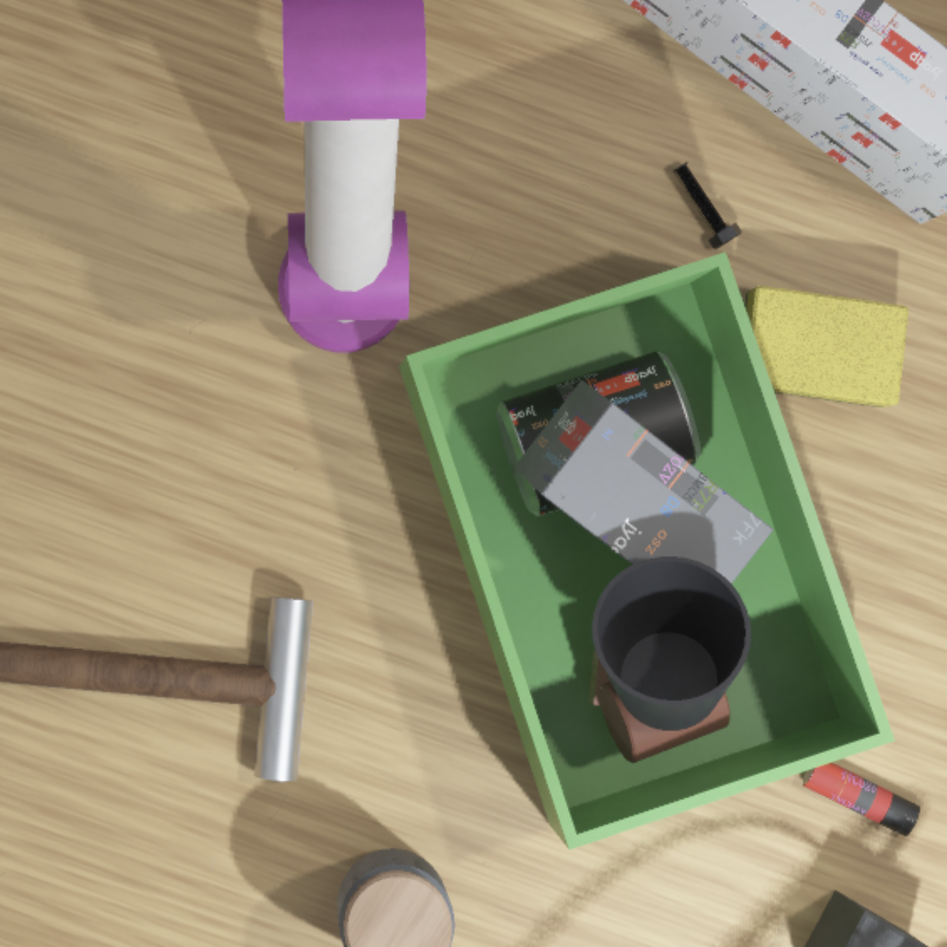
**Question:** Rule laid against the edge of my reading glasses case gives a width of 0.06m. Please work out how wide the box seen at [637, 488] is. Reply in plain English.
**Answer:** The true width of the box seen at [637, 488] is 0.07m.

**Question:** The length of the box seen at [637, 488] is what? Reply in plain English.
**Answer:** The overall length of the box seen at [637, 488] works out to 0.14m.

